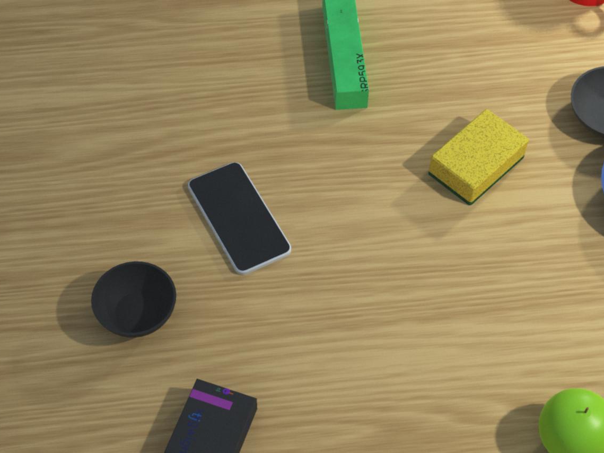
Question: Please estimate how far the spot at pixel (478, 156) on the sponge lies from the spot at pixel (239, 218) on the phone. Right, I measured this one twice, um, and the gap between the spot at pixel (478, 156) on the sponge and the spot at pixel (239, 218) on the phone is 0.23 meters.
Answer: 0.23 meters

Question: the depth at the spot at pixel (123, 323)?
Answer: 1.02 meters

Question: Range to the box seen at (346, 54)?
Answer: 1.16 meters

